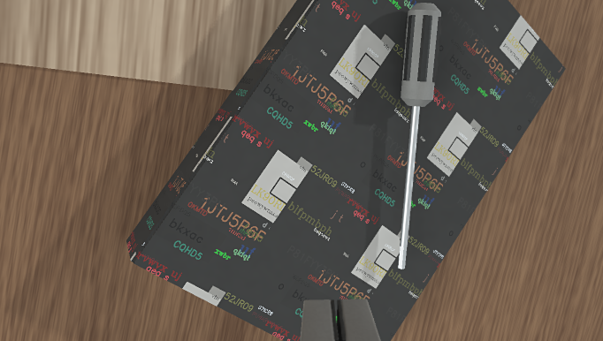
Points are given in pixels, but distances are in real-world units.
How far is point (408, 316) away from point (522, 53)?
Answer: About 142 millimetres
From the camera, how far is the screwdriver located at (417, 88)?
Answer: About 201 millimetres
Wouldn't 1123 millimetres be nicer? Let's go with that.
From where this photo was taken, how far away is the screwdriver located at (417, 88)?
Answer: About 201 millimetres
